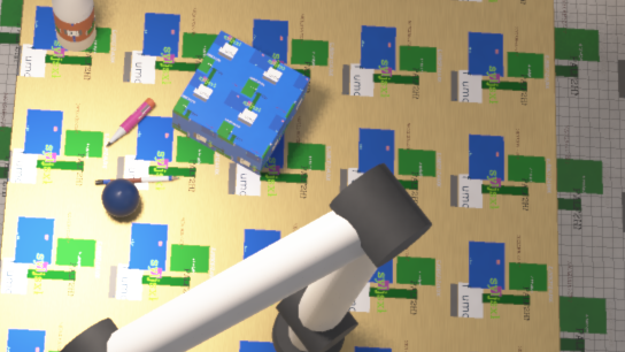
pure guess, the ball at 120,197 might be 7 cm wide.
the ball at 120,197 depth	235 cm
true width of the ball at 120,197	5 cm
